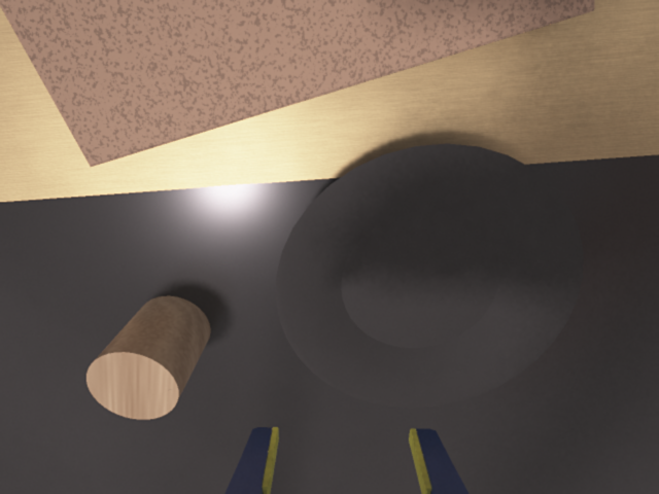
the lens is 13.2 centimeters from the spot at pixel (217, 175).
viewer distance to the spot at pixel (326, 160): 12.9 centimeters
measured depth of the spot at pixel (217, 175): 13.2 centimeters
